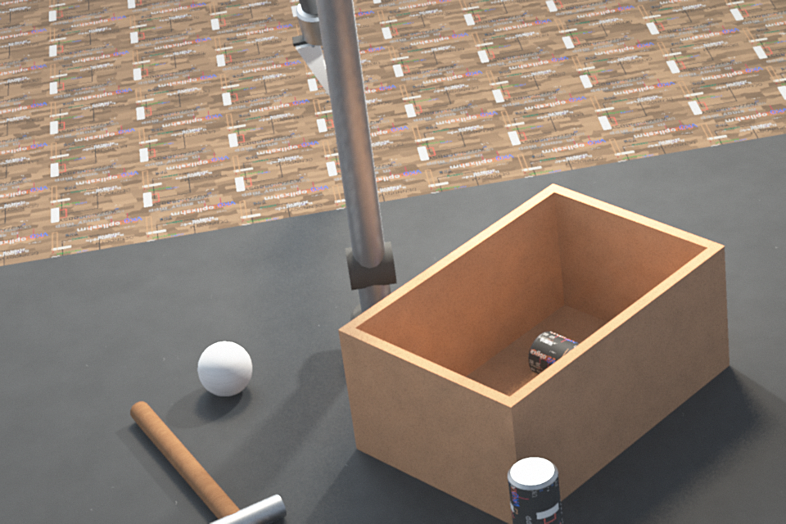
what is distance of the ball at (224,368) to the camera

The depth is 2.73 m.

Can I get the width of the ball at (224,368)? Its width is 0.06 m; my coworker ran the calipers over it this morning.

0.06 m wide.

